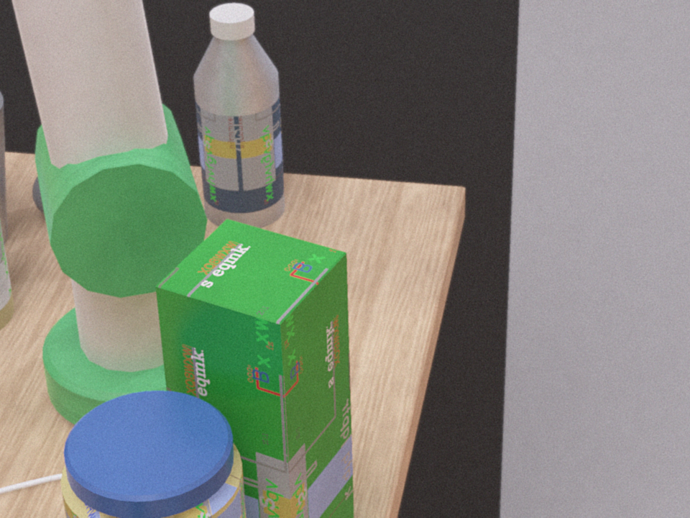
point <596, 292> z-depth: 104.5 inches
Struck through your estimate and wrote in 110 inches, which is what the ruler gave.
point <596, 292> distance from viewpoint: 110 inches
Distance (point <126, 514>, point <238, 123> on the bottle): 18.8 inches
